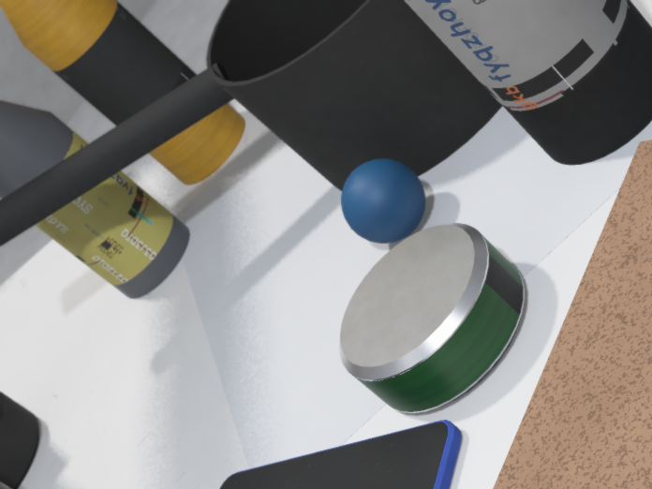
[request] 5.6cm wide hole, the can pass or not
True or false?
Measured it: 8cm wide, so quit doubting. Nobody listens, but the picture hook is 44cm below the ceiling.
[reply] false
